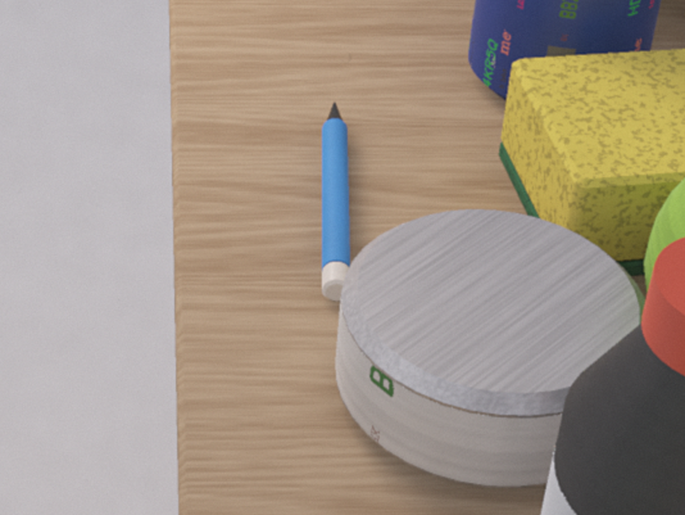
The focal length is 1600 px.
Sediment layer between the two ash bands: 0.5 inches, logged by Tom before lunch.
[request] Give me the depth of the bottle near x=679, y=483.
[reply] About 12.1 inches
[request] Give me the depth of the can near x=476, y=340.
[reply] About 16.8 inches
